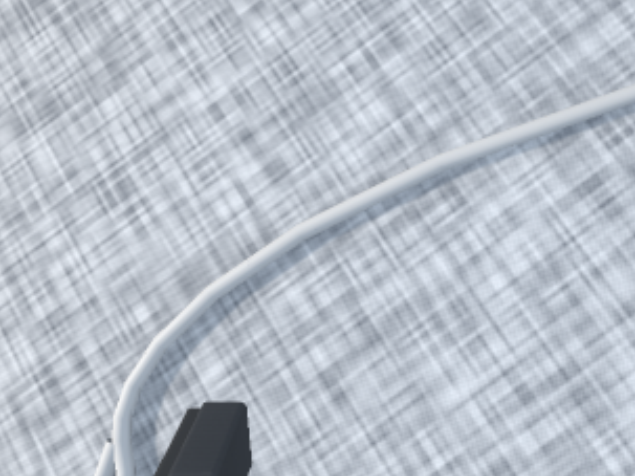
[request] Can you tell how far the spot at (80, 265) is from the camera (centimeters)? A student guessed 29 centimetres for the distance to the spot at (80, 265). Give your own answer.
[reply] Around 27.4 centimetres.
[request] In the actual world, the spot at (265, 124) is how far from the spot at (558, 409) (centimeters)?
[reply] Estimated: 14 centimetres.
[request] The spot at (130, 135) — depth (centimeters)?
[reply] About 27.3 centimetres.
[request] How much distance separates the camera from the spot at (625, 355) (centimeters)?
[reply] Roughly 20.8 centimetres.
